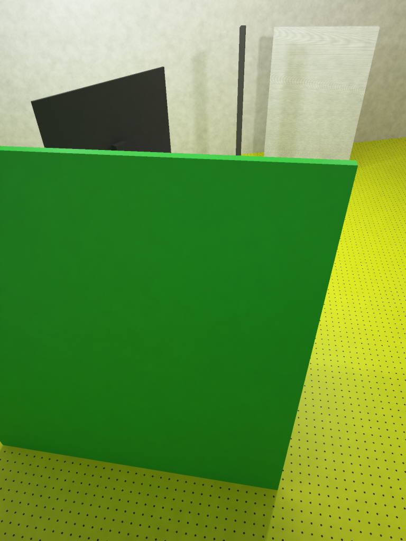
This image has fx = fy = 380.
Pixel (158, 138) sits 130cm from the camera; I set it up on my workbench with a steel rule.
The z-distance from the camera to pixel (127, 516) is 114.4cm.
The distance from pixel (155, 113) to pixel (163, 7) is 178cm.
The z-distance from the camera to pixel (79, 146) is 107.3cm.
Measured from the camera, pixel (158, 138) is 130cm away.
